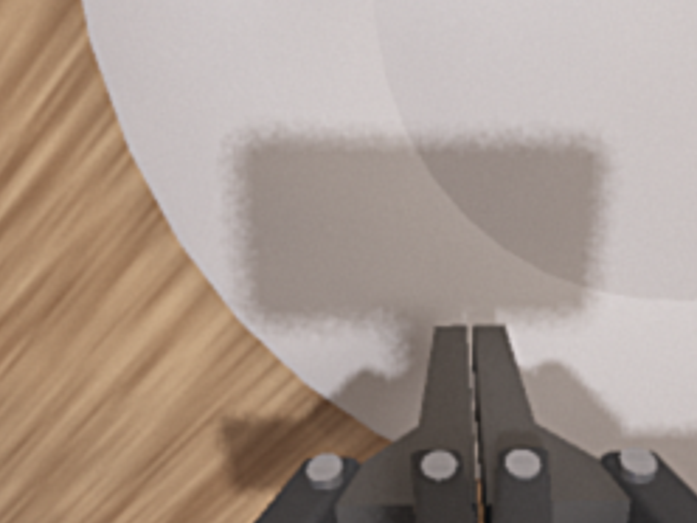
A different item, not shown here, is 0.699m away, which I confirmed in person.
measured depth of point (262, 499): 0.175m
